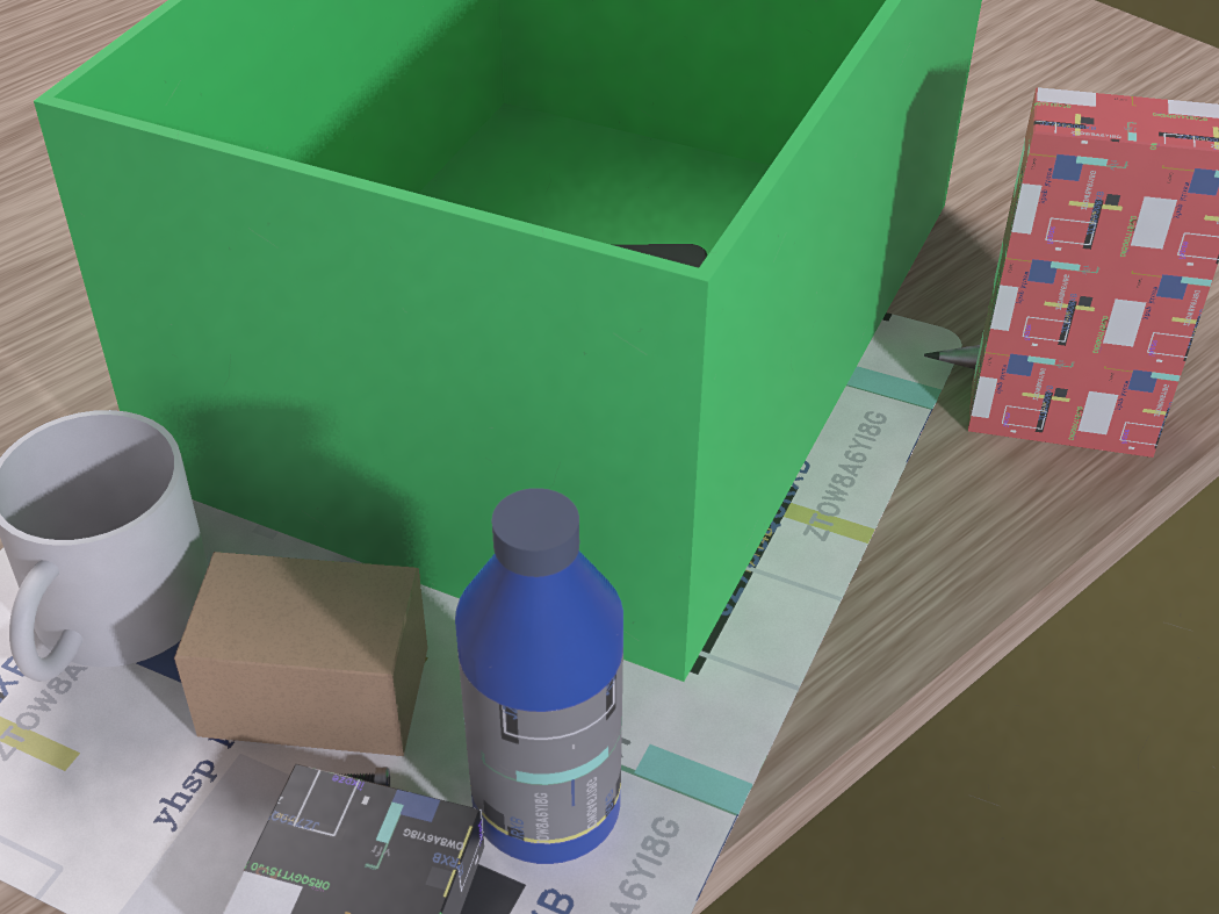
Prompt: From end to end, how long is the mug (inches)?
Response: About 4.6 inches

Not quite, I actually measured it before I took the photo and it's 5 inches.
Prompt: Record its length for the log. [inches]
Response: 5 inches

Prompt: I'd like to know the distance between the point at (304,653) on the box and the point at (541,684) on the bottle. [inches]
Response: About 5.7 inches

